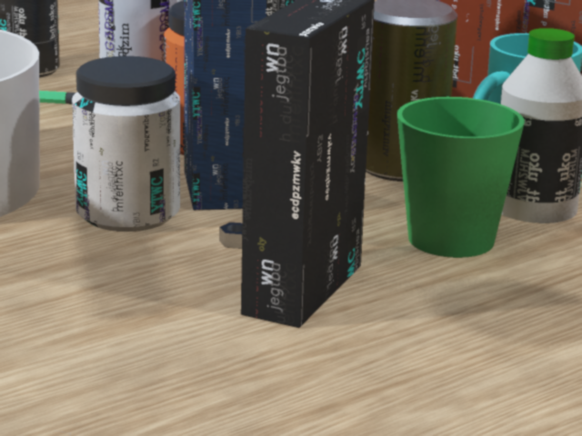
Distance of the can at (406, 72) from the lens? 42 in
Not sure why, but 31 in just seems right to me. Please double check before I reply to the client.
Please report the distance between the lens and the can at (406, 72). 42 in
